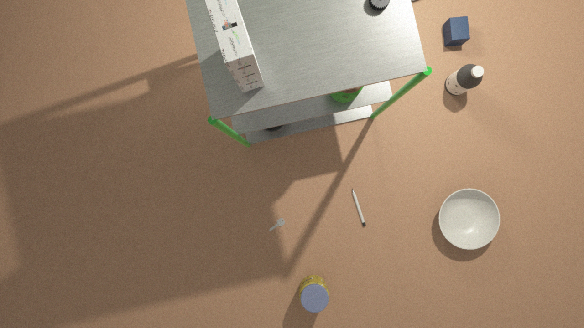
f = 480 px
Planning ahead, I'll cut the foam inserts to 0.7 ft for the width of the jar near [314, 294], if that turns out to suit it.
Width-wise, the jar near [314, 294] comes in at 0.3 ft.
